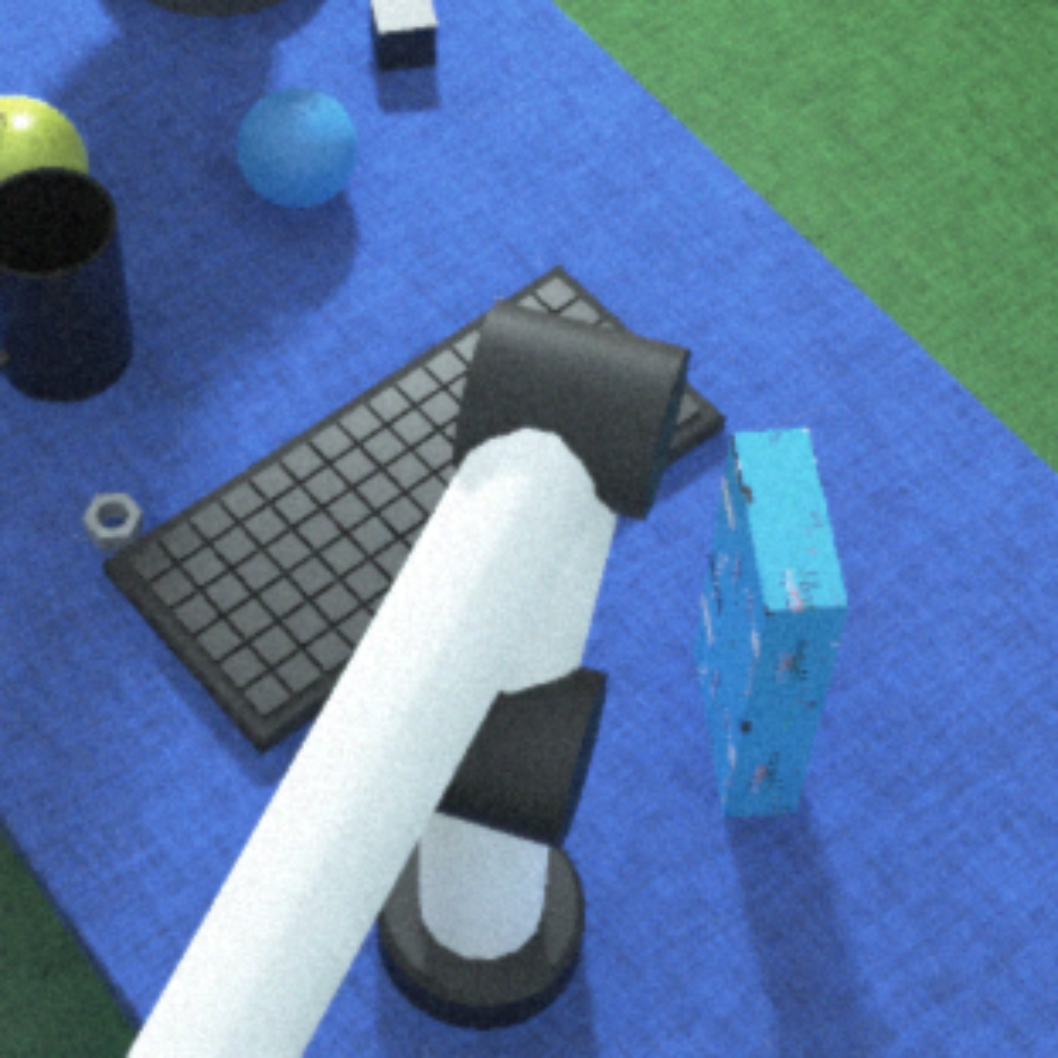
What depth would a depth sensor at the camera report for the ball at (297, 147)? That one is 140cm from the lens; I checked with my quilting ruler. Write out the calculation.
Distance ~ 140.0 cm (as stated)
No estimate is needed, so the answer is 140.0 cm.
